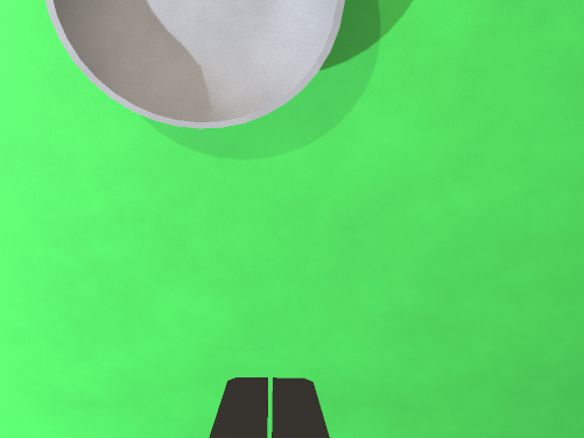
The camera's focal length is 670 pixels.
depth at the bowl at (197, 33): 11 in
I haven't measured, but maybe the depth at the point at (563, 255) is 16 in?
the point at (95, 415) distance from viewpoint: 18 in
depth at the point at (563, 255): 15 in
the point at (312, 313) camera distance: 16 in
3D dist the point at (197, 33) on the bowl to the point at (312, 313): 7 in
